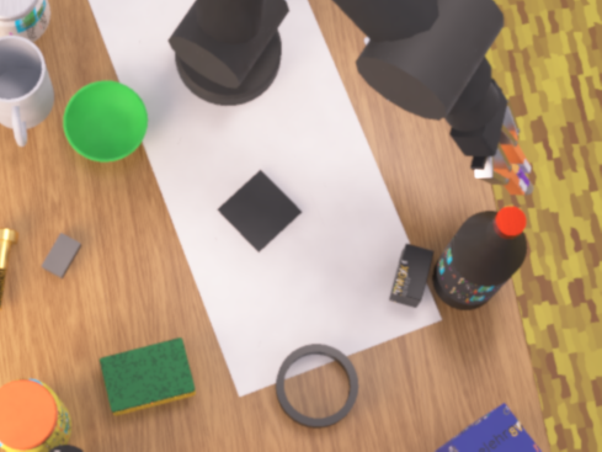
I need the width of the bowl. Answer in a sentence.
The span of the bowl from edge to edge is 10 centimeters.
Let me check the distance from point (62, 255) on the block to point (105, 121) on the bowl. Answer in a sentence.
The vector from point (62, 255) on the block to point (105, 121) on the bowl has a length of 17 centimeters.
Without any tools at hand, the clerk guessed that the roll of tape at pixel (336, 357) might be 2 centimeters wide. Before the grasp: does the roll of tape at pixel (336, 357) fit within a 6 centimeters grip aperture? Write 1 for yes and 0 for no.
0
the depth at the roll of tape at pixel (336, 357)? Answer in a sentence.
The range from the camera to the roll of tape at pixel (336, 357) is 179 centimeters.
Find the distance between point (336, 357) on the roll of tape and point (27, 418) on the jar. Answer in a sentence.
A straight line from point (336, 357) on the roll of tape to point (27, 418) on the jar would be 37 centimeters long.
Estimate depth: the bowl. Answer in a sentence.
The camera is separated from the bowl by 189 centimeters.
